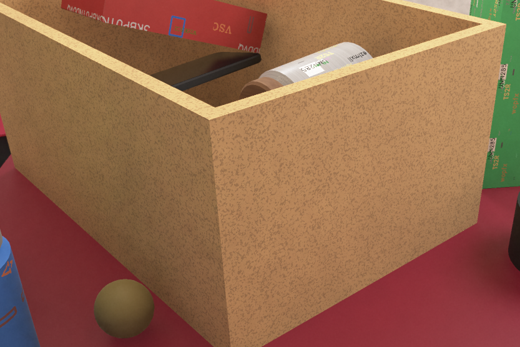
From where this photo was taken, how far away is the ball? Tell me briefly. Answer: 43.2 centimetres from the camera.
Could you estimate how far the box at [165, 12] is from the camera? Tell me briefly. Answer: Roughly 58.2 centimetres from the viewpoint.
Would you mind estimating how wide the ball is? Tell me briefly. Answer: My estimate is 3.8 centimetres.
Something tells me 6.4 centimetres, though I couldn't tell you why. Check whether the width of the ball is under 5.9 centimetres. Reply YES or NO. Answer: YES
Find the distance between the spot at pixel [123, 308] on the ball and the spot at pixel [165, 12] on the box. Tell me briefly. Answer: I get 28.4 centimetres.
